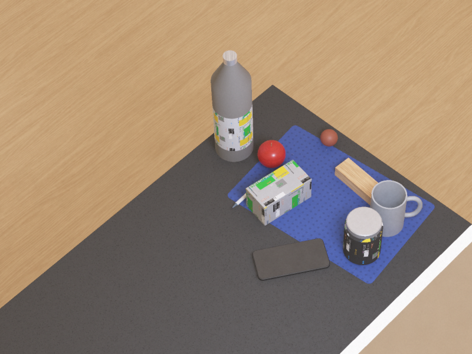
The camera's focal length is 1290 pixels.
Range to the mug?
about 2.83 metres

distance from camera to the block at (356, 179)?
about 2.87 metres

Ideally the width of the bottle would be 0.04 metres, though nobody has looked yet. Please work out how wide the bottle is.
about 0.09 metres

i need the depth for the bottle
about 2.79 metres

